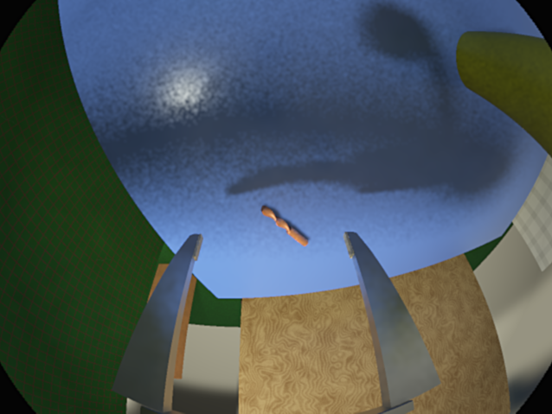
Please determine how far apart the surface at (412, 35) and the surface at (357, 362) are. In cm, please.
53.2 centimeters.
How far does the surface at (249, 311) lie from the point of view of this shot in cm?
45.8 centimeters.
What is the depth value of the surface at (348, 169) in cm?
14.6 centimeters.
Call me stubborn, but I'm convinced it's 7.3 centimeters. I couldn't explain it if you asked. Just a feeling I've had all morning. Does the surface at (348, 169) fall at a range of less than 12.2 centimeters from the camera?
No.
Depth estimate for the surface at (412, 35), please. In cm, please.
7 centimeters.
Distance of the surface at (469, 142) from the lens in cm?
11.9 centimeters.
